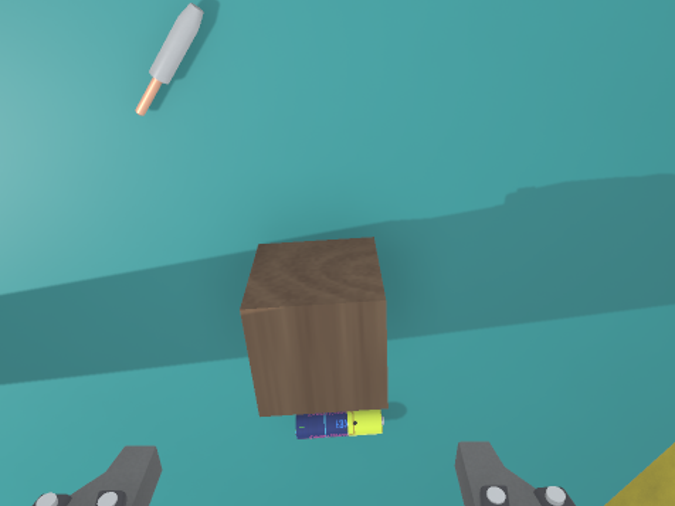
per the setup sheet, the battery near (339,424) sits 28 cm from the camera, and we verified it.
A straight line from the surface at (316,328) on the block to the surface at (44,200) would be 14.1 cm long.
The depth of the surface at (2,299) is 25.2 cm.
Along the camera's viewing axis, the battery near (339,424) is 28 cm out.
